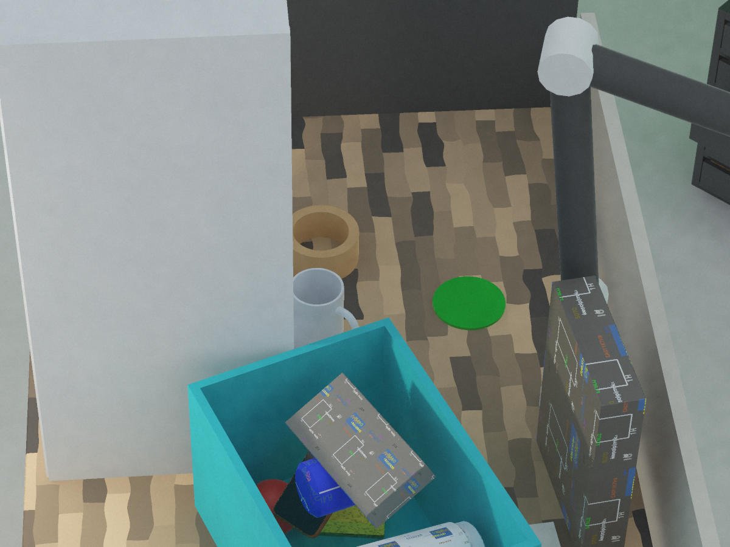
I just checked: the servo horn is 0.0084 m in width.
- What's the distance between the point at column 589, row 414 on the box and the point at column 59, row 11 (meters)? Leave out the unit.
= 0.75
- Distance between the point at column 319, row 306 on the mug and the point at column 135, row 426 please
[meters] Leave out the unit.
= 0.3
